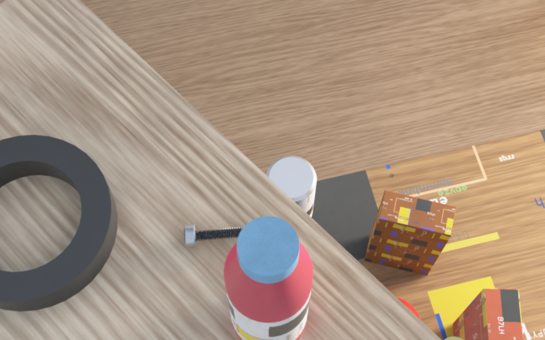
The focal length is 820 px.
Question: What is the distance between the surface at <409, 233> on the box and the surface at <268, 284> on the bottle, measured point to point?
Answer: 62.9 cm

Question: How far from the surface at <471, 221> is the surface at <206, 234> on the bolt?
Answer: 71.5 cm

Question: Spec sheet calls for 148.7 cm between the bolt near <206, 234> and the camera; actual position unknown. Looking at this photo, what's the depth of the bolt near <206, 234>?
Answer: 53.2 cm

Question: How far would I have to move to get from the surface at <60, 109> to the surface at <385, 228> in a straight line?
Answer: 53.2 cm

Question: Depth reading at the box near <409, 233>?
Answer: 100.5 cm

